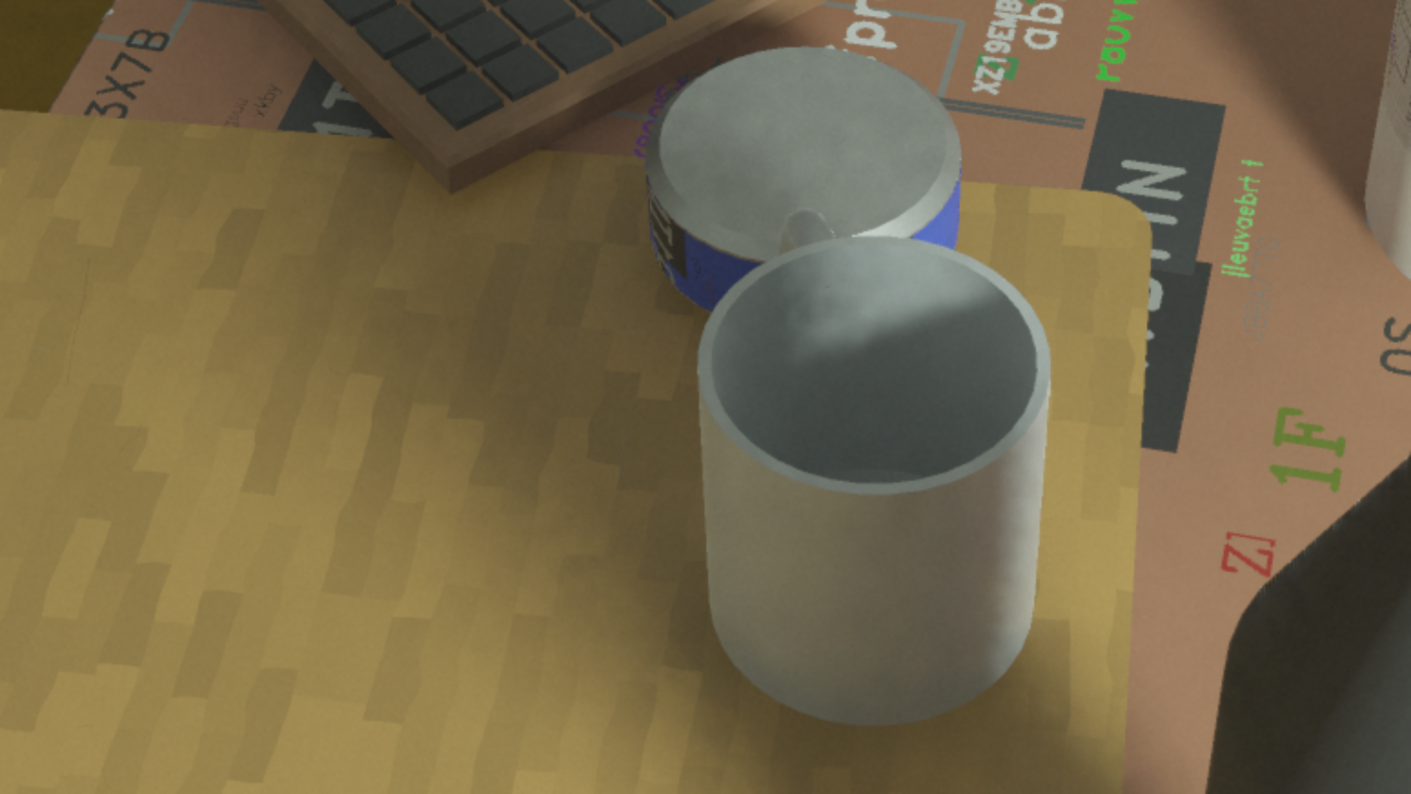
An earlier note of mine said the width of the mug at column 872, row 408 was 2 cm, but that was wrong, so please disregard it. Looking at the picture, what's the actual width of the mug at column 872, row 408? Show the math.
Depth ≈ 66.9 cm
Edge pixels: (703, 457), (1041, 481)
Apparent size = sqrt((1041 - 703)^2 + (481 - 457)^2) = 339 px
Focal length ≈ 2970 px
Physical size = depth * apparent size / focal length = 66.9 * 339 / 2970 = 7.6 cm
